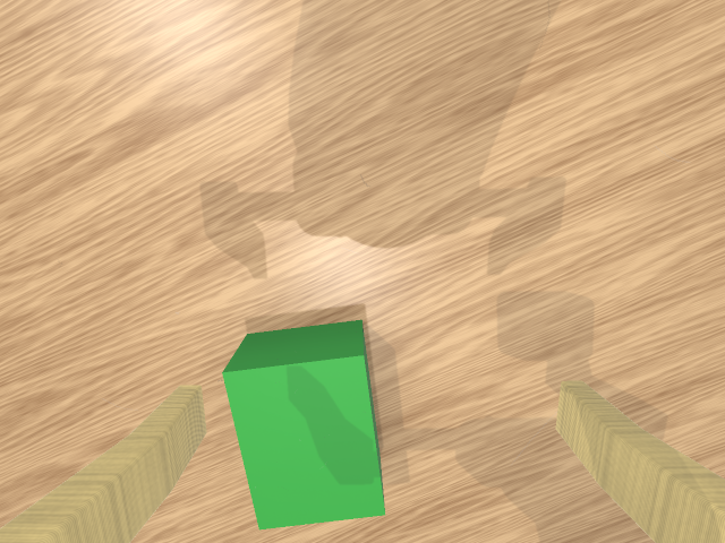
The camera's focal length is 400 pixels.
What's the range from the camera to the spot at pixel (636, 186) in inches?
Roughly 7.2 inches.

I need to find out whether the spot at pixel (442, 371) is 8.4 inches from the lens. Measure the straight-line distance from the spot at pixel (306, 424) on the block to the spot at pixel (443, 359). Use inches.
Roughly 3 inches.

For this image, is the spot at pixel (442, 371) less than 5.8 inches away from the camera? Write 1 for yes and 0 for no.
0

